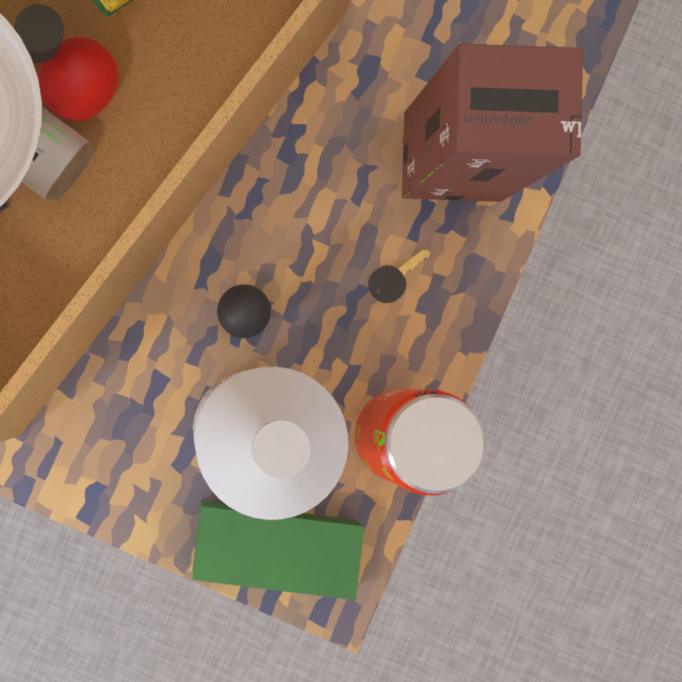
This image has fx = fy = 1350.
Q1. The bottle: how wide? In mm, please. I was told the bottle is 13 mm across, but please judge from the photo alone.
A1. 86 mm

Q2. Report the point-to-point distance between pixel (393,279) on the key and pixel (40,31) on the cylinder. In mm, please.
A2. 315 mm

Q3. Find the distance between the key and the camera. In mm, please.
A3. 1008 mm

